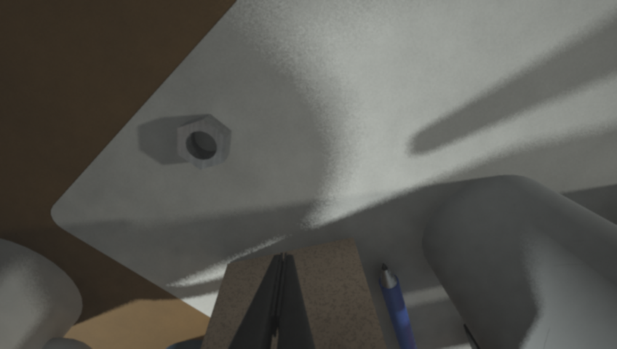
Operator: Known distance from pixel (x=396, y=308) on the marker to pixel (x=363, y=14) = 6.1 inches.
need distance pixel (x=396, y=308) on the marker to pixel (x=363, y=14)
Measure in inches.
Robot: 6.1 inches
